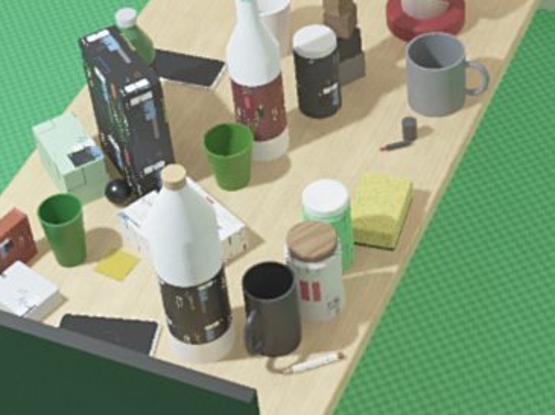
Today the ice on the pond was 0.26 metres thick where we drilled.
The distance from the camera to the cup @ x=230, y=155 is 2.23 metres.
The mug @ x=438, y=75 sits 2.31 metres from the camera.
